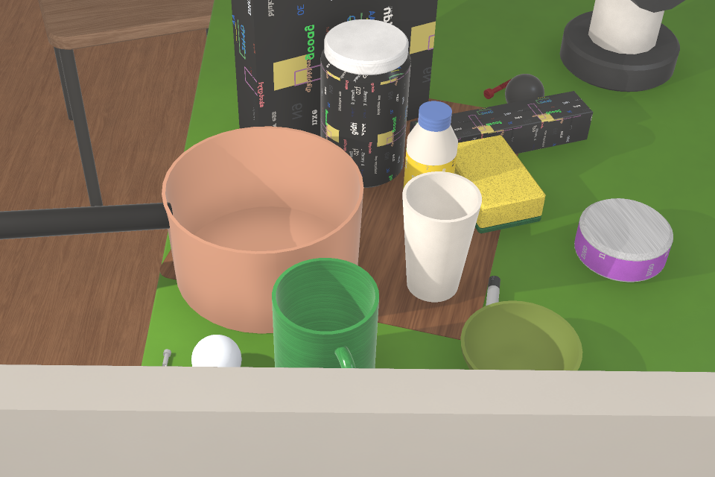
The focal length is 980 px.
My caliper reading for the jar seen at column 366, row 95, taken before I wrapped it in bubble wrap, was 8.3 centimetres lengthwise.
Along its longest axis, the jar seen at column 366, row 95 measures 8.3 centimetres.
